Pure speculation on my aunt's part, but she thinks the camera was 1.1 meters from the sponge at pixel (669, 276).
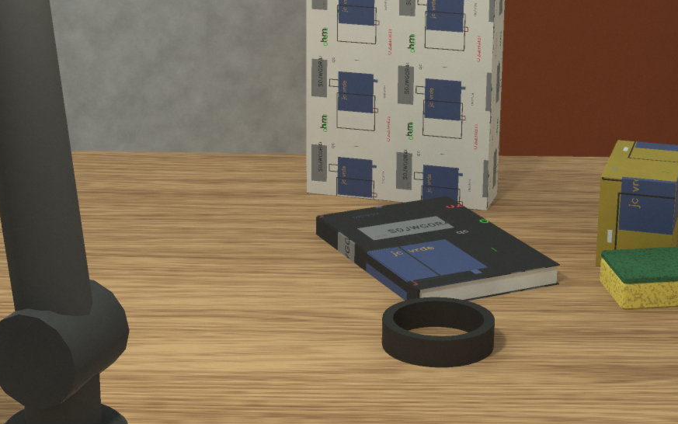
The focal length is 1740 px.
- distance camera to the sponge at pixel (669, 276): 1.53 meters
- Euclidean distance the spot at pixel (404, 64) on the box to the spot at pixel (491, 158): 0.13 meters
